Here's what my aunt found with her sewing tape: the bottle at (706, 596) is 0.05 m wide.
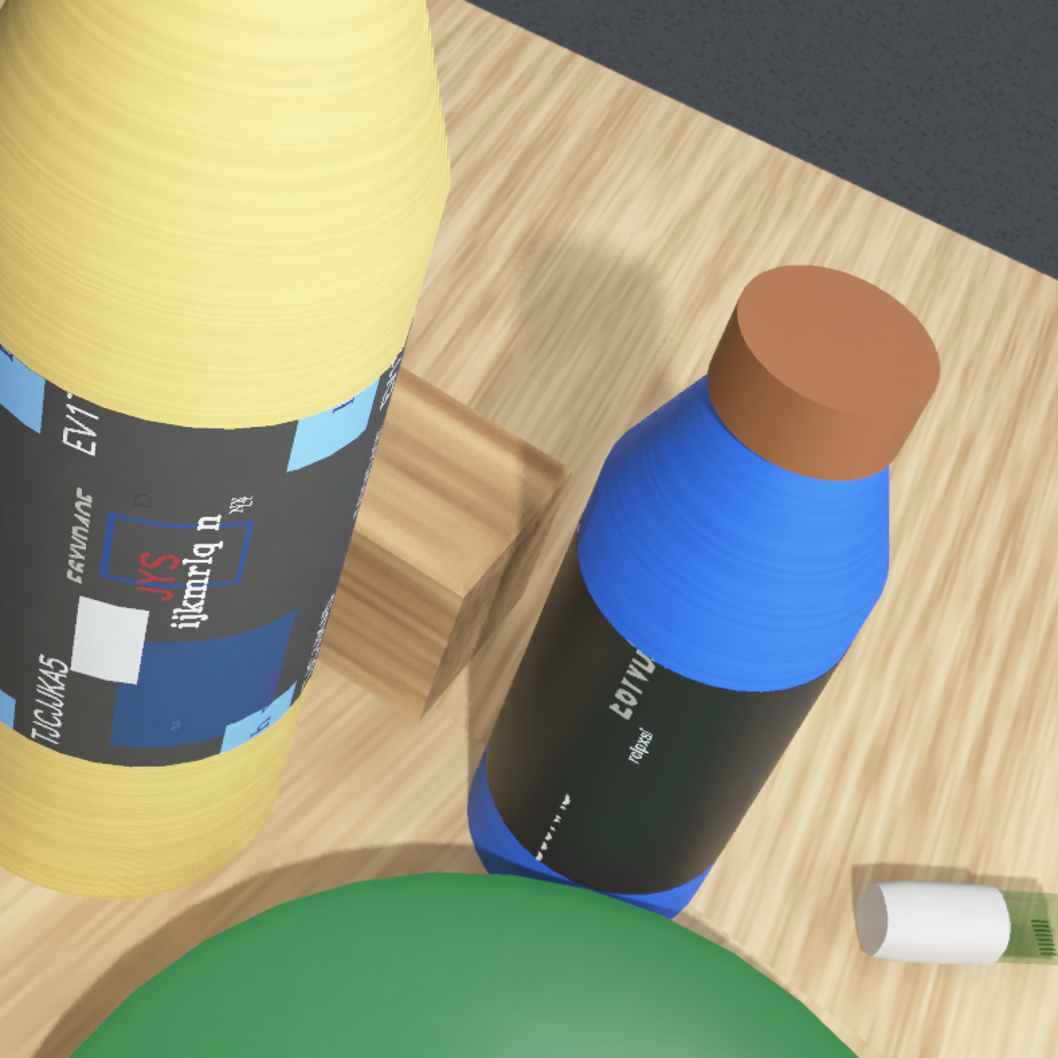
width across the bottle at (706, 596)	0.05 m.
